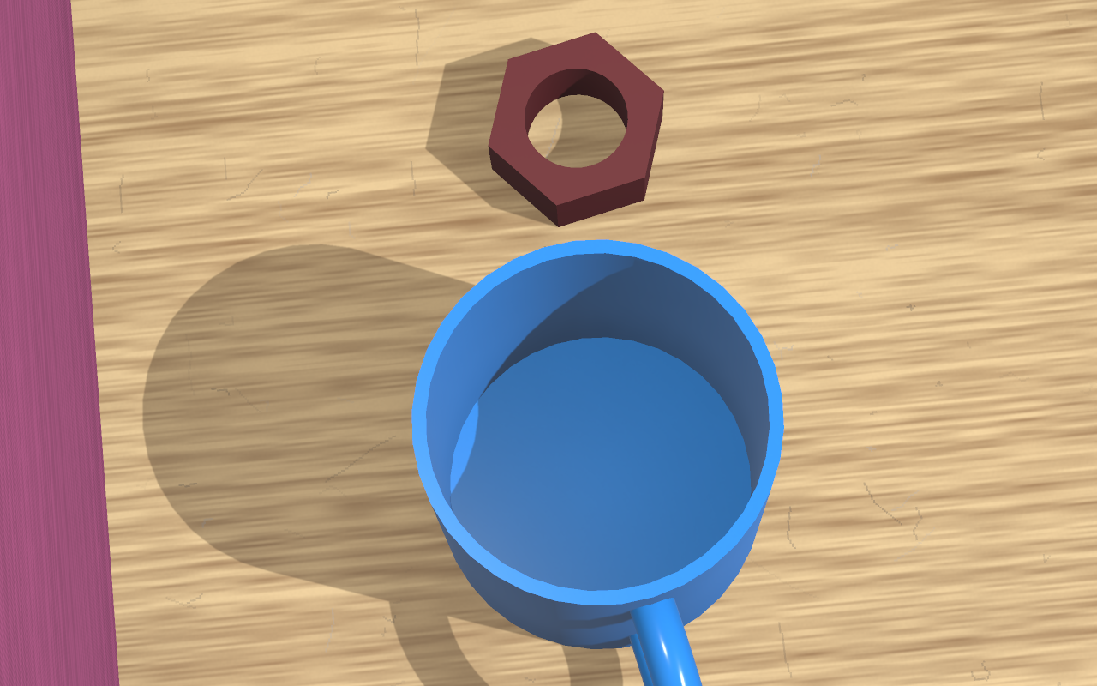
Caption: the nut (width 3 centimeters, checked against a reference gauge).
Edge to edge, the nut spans 3 centimeters.
